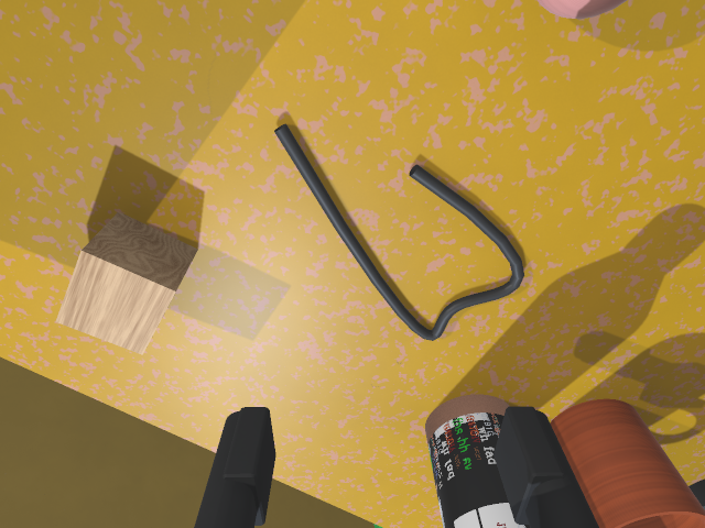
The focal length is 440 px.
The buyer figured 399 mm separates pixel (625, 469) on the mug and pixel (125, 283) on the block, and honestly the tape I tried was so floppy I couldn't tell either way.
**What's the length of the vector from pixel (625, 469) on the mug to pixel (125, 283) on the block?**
294 mm

